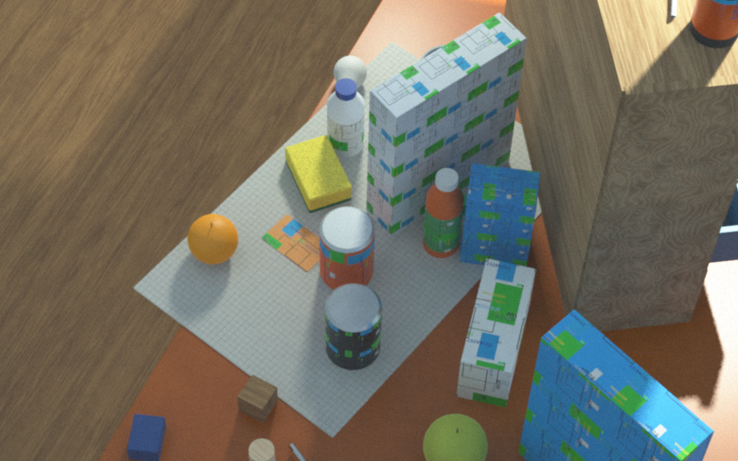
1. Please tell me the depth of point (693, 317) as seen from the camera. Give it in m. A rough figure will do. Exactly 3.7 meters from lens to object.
3.7 meters
